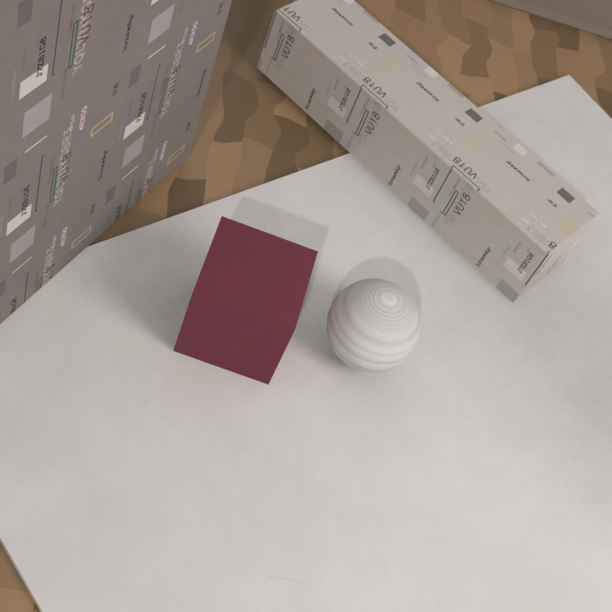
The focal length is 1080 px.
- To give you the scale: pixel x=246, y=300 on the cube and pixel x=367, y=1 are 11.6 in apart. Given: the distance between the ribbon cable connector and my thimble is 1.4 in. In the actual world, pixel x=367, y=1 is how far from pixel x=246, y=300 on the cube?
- 11.6 in
